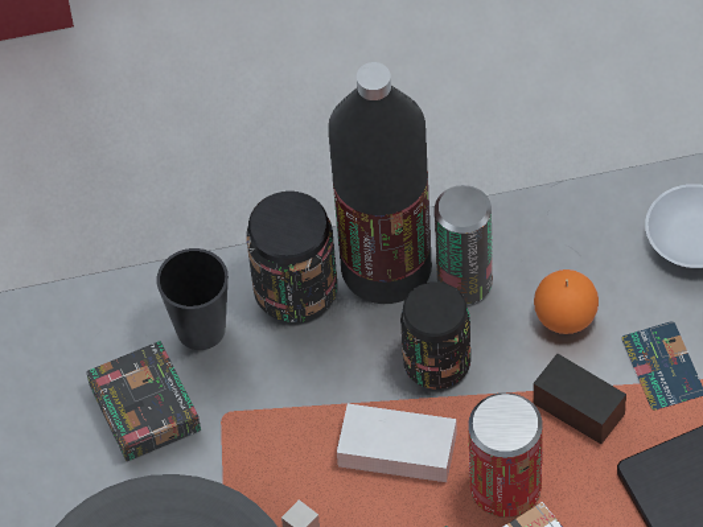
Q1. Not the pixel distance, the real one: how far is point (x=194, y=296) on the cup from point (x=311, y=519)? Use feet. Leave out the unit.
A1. 0.9

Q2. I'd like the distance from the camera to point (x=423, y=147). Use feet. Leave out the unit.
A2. 9

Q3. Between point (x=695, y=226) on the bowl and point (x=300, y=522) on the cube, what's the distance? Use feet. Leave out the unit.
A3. 1.6

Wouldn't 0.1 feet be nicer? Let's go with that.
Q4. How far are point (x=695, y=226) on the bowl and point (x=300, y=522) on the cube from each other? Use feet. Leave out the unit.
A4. 1.6

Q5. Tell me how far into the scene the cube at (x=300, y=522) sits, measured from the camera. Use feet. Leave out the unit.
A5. 9.1

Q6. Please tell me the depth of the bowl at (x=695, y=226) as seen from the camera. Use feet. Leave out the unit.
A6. 9.6

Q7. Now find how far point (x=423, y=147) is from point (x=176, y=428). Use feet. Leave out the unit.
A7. 1.2

